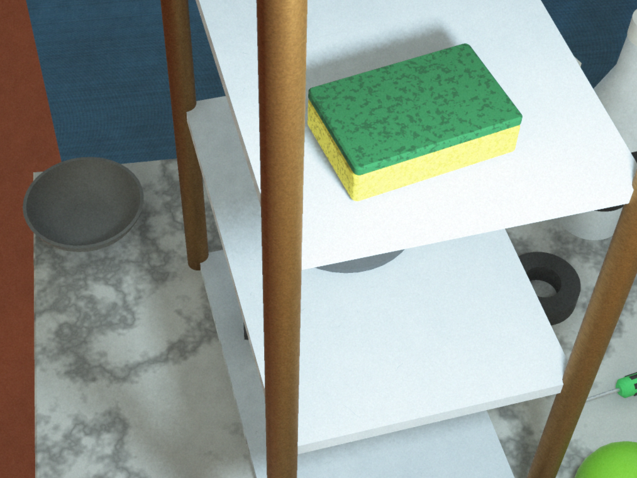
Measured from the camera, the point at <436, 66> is 59.3 cm away.
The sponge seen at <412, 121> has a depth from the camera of 56.9 cm.
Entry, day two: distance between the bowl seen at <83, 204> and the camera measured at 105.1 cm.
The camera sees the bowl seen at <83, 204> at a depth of 105.1 cm.
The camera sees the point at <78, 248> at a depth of 98.8 cm.
